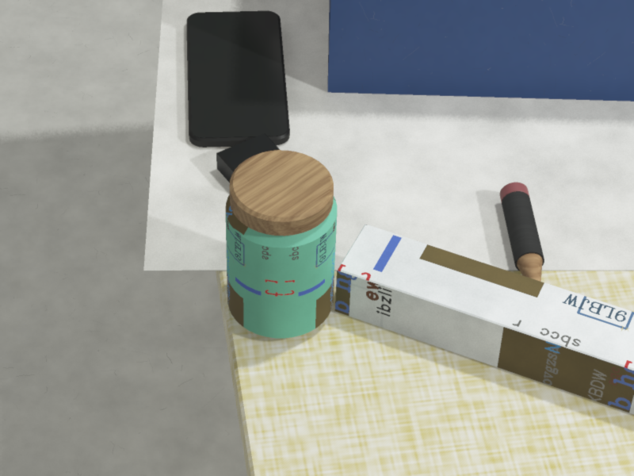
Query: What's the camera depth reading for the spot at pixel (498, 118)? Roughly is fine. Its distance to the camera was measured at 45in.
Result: 45in, going by the figure you gave.
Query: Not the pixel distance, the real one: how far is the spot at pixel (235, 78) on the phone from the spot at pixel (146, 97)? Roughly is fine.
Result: I get 38in.
